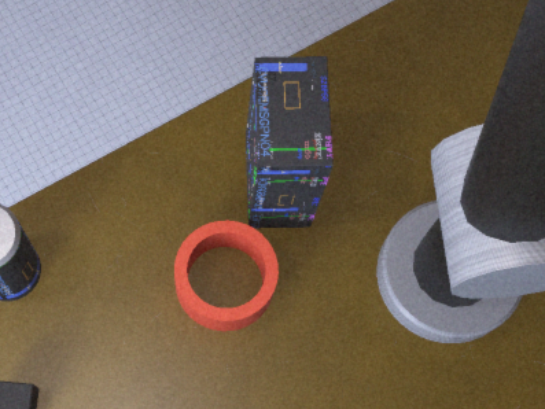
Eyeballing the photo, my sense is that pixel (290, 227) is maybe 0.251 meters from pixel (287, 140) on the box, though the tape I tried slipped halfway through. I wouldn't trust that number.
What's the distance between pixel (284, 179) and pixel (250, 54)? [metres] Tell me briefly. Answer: Estimated: 0.989 meters.
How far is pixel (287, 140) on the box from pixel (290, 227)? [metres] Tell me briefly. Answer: 0.17 meters
